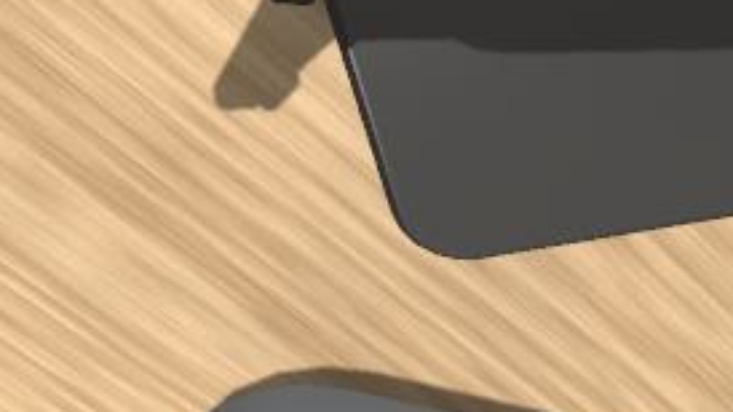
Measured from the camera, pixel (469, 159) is 0.153 meters away.
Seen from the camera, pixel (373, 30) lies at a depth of 0.143 meters.
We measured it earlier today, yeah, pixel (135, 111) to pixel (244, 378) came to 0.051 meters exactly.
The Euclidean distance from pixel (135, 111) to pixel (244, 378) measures 0.051 meters.
